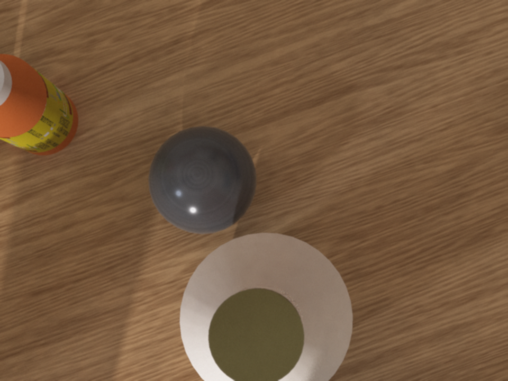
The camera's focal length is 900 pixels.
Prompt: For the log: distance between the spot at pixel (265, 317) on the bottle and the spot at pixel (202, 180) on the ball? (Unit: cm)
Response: Around 24.8 centimetres.

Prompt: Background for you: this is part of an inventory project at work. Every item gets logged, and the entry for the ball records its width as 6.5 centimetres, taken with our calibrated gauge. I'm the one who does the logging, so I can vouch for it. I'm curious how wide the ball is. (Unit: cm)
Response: It's 6.5 centimetres, as stated.

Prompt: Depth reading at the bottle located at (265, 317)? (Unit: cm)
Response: 28.1 centimetres from the camera.

